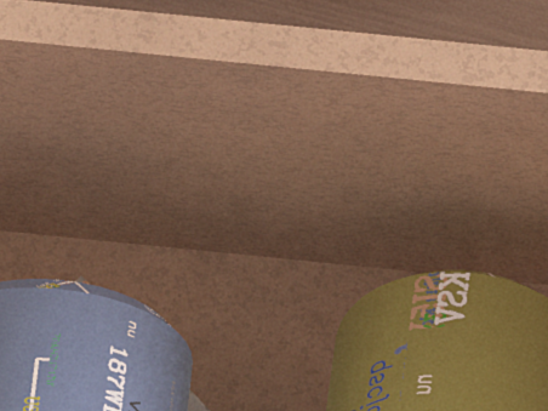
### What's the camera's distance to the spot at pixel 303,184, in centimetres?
164 cm

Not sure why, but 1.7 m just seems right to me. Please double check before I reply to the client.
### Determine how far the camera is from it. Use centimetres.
164 cm

